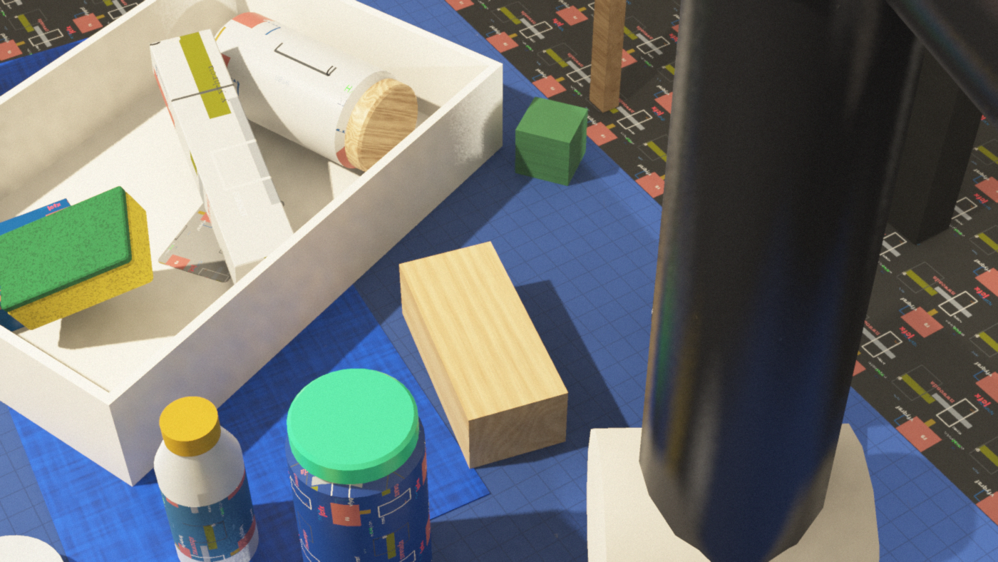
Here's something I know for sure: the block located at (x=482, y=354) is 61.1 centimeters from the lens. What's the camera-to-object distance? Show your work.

Distance from the camera = 61.1 cm (given)
No estimate is needed, so the answer is 61.1 cm.
